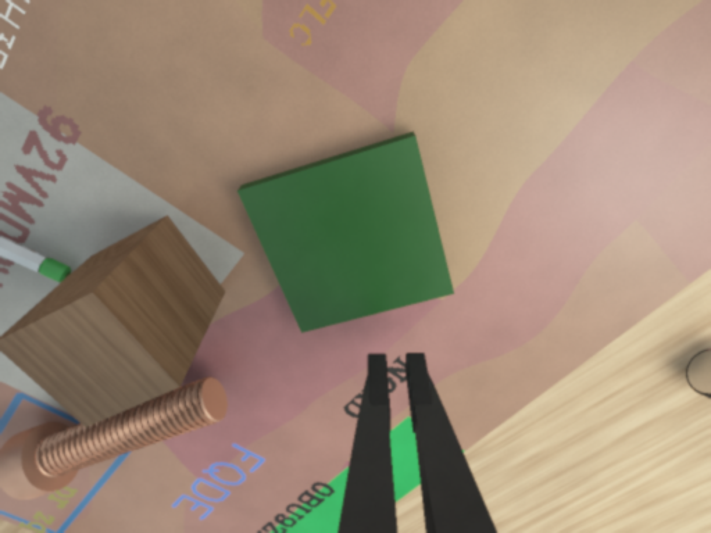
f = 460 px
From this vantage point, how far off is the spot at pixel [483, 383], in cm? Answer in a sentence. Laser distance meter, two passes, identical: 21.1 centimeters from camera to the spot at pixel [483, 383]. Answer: No need to estimate: it's 21.1 centimetres.
